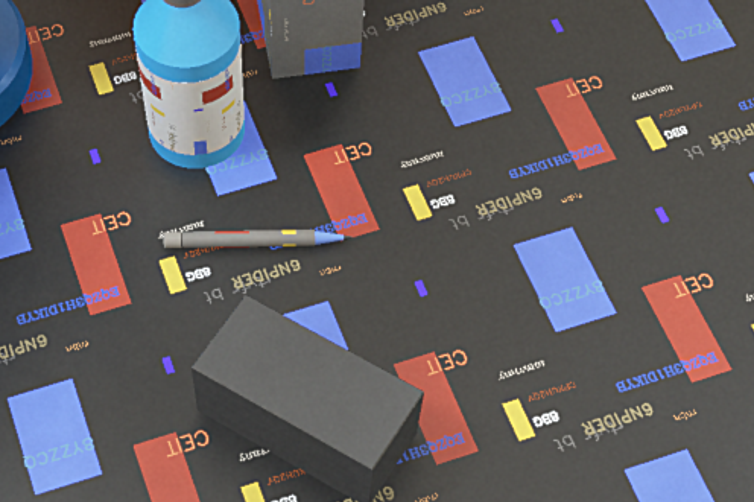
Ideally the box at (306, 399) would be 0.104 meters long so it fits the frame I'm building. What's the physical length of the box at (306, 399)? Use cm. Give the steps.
Distance ~ 80.6 cm
Opposite edges: (210, 343), (402, 453)
Size in the image = sqrt((402 - 210)**2 + (453 - 343)**2) = 221 px
Focal length ~ 1360 px
True size = distance * size in the image / focal length = 80.6 * 221 / 1360 = 13.1 cm
